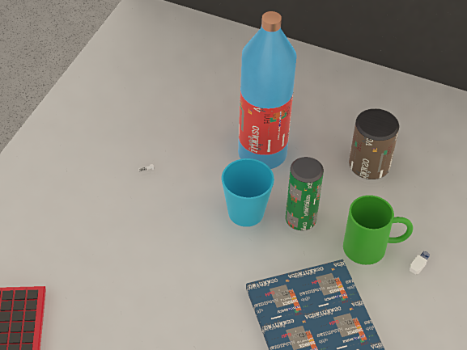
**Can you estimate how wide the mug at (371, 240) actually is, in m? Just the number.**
0.11

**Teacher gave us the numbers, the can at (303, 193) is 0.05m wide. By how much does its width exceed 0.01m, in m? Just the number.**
0.04

